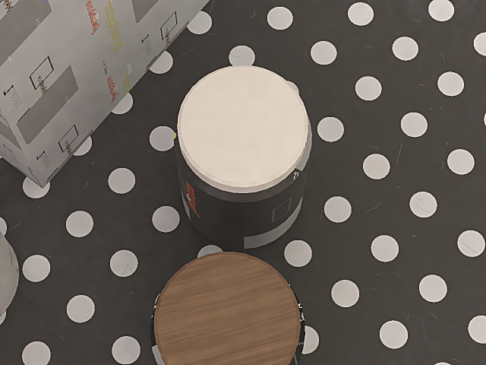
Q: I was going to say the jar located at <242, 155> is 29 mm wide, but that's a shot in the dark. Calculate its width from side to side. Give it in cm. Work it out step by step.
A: Distance from the camera ≈ 64.6 cm
Endpoints: (175, 157), (309, 157)
Size in pixels = 309 - 175 = 134 px
Focal length ≈ 1120 px
Actual size = distance from the camera · size in pixels / focal length = 64.6 · 134 / 1120 = 7.7 cm
